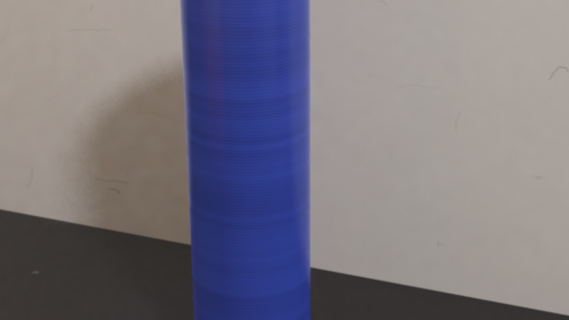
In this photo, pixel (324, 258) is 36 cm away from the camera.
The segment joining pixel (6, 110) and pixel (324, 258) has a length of 11.7 cm.
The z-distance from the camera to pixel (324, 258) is 36 cm.
